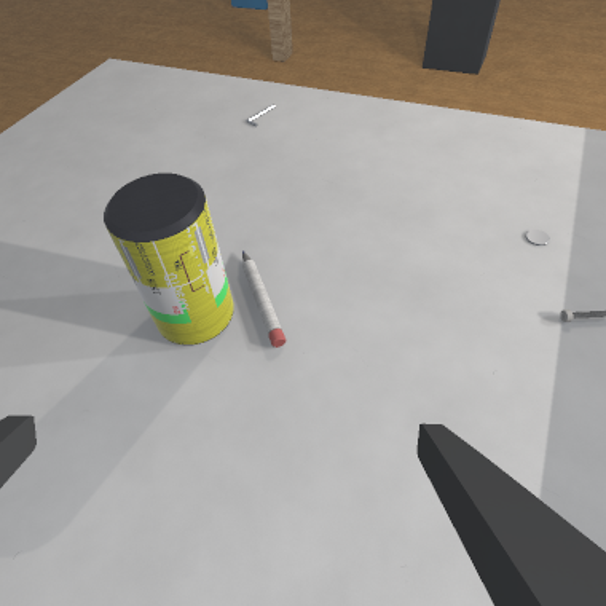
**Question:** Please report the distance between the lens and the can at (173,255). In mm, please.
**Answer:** It's roughly 281 millimetres from the lens.

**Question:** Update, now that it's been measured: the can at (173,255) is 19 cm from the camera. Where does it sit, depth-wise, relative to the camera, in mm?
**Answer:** The camera is 190 millimetres from the can at (173,255).

